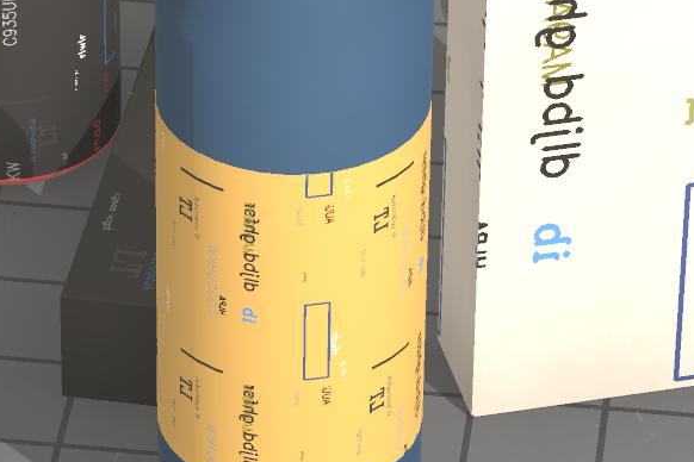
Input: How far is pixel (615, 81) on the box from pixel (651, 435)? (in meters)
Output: 0.12 m.
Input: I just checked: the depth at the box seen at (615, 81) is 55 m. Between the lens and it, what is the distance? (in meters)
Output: That 55 m doesn't fit this picture. I'd estimate 1.54 m.
